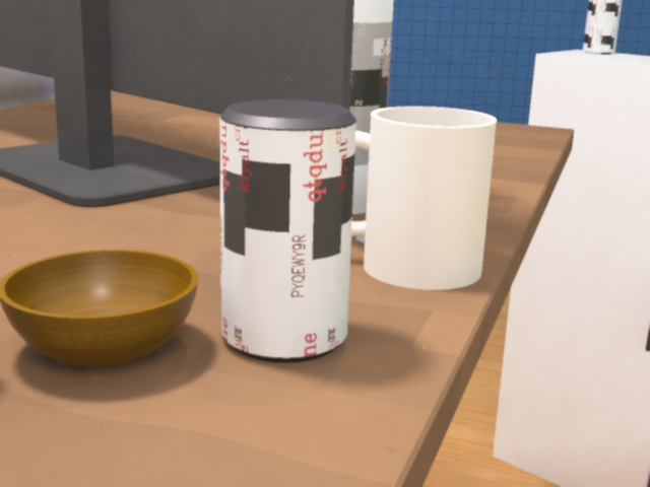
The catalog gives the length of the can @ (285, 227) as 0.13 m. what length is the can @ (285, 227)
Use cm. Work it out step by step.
True size = 13.0 cm (your figure)
There's nothing to calculate: the length is 13.0 cm.
